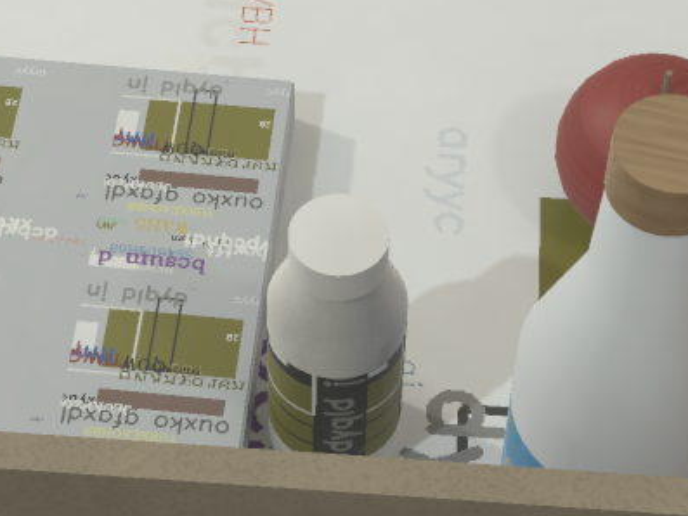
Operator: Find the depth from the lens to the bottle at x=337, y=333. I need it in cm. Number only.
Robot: 68.3
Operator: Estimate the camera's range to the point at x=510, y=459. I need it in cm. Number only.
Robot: 64.5
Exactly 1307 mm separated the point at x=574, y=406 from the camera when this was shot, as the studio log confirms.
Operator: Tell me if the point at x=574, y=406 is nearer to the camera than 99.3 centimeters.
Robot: No
